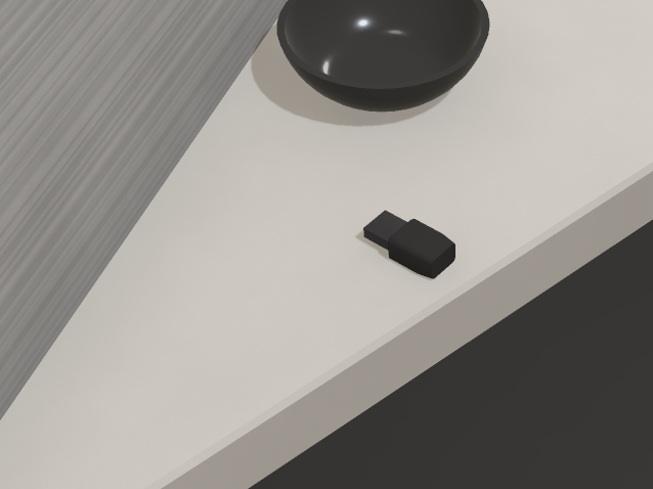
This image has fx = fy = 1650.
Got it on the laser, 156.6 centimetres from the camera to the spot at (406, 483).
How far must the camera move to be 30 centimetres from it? 126.6 centimetres
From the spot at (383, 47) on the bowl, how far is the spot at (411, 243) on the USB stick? Around 12 centimetres
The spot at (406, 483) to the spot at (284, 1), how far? Around 95.5 centimetres
